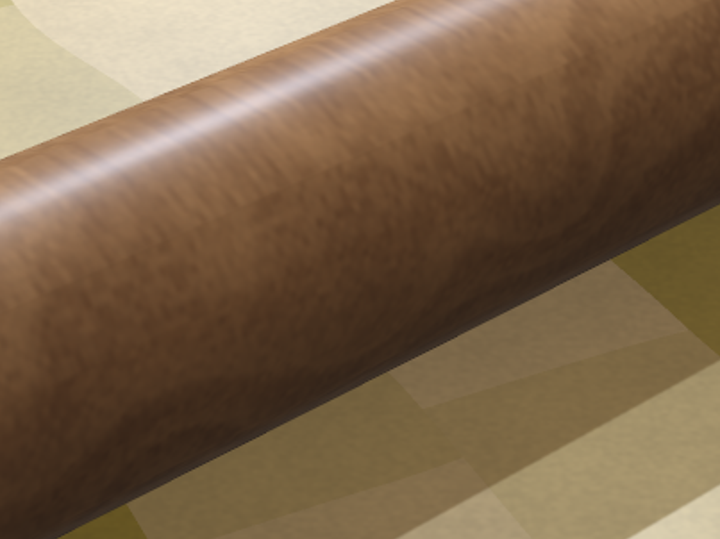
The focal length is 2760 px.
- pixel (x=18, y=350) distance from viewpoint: 173 mm
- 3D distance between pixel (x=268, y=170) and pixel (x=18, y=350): 23 mm
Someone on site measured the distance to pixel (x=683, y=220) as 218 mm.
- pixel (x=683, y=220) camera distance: 218 mm
